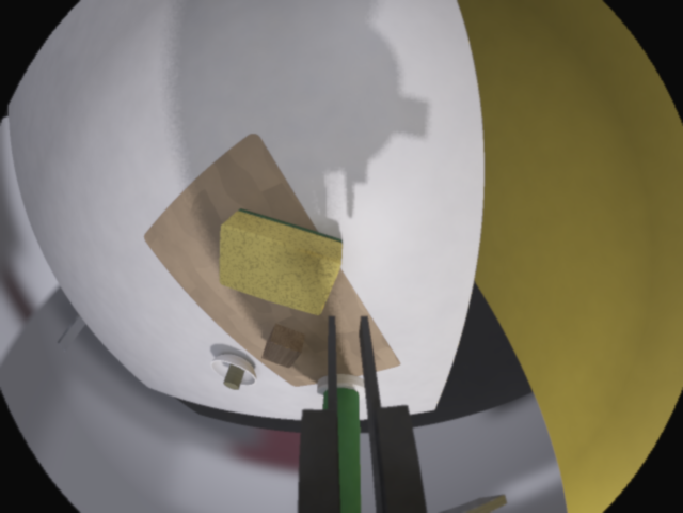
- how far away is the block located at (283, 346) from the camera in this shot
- 259 millimeters
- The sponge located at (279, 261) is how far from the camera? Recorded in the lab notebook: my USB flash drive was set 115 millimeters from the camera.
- 182 millimeters
